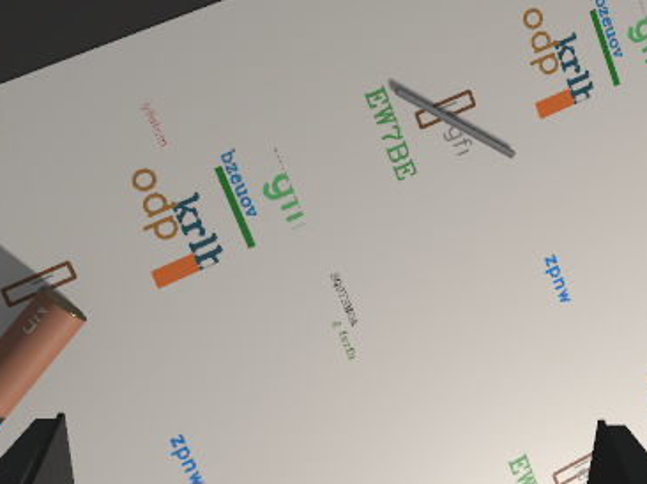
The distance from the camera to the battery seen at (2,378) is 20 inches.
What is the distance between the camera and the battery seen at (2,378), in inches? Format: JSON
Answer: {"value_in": 20}
